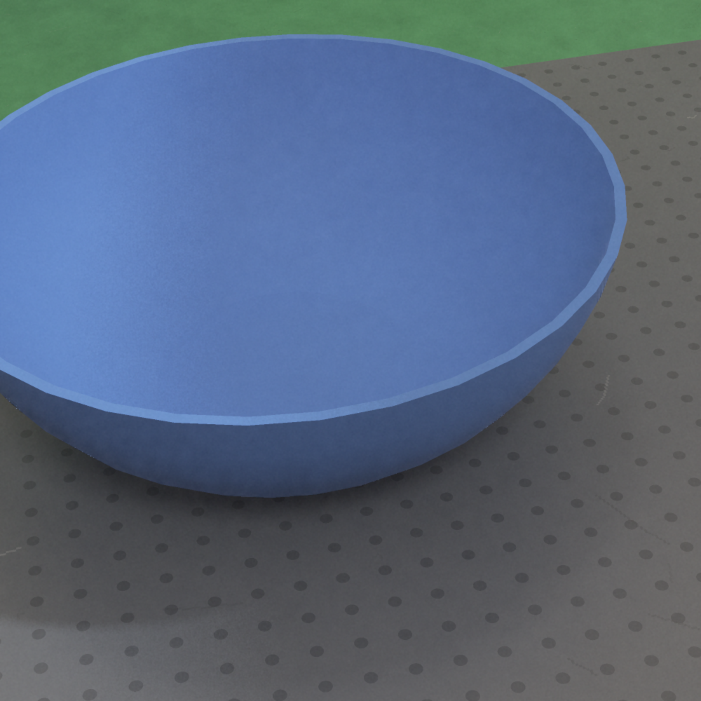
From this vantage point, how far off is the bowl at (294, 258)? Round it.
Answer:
0.5 metres
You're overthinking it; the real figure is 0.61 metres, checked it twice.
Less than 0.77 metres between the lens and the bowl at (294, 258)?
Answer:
yes
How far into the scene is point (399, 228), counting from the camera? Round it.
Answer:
0.6 metres
